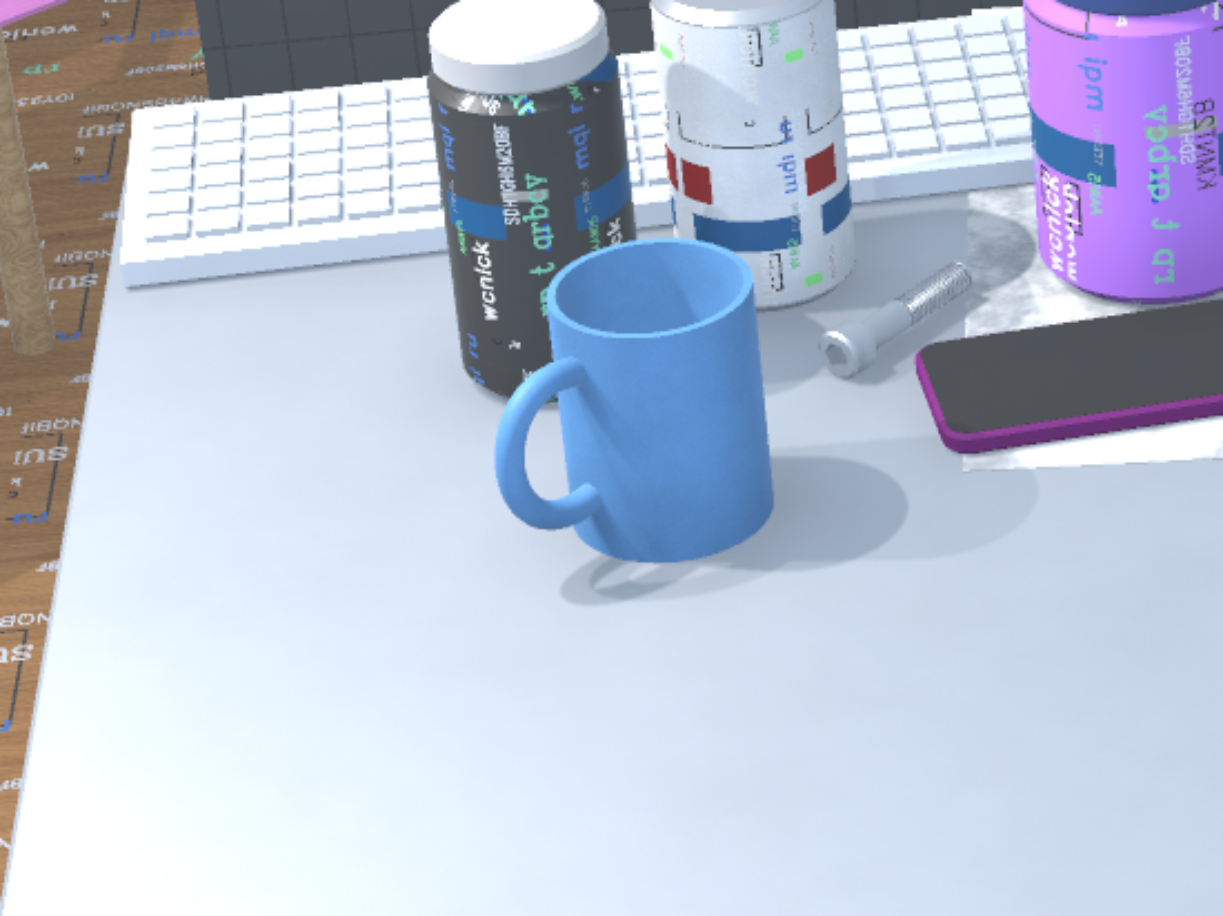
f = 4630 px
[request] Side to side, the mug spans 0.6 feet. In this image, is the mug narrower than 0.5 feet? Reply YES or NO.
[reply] NO
